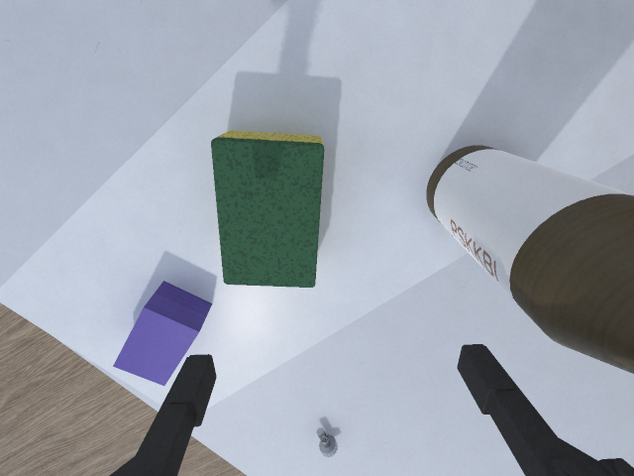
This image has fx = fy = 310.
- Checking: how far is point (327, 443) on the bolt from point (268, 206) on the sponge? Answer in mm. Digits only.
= 275
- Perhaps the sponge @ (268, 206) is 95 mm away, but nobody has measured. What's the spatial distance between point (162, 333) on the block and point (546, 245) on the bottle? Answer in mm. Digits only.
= 236
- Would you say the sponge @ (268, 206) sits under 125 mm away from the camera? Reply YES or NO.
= NO.
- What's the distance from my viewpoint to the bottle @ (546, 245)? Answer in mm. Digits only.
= 109
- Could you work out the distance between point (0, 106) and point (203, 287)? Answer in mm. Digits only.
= 167
